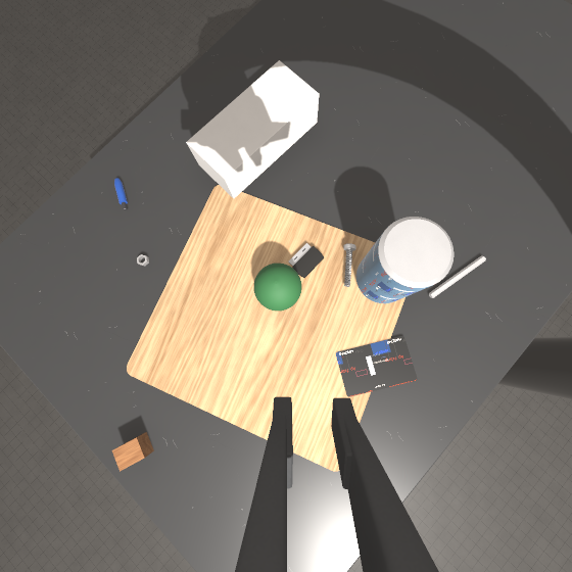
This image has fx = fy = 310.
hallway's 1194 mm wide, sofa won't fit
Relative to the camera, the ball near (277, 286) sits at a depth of 341 mm.
